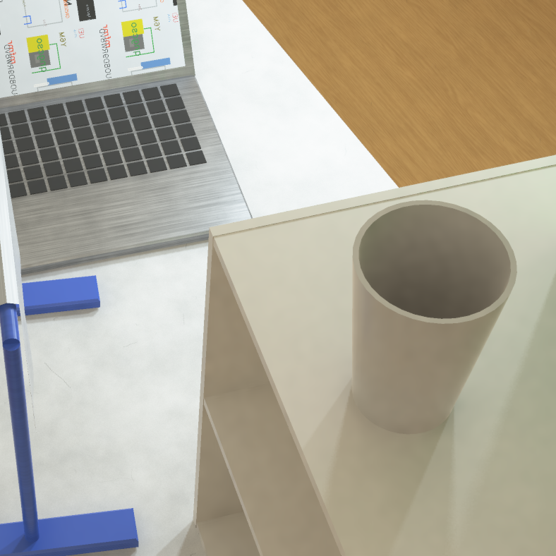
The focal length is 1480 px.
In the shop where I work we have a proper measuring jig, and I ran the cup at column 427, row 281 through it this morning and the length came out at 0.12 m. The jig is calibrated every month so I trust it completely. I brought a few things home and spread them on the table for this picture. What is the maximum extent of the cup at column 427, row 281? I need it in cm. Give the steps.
Real span = 12.0 cm (your figure)
Answer: 12.0 cm
